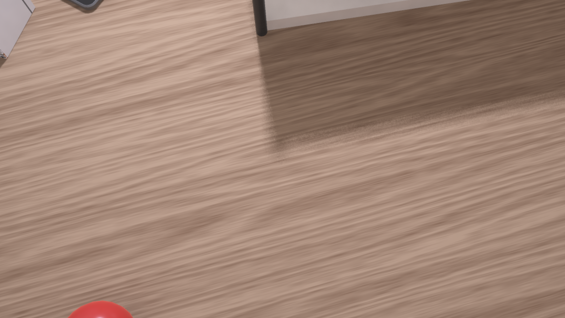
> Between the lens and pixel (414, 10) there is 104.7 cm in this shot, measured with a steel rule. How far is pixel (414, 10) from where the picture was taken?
104.7 cm from the camera.
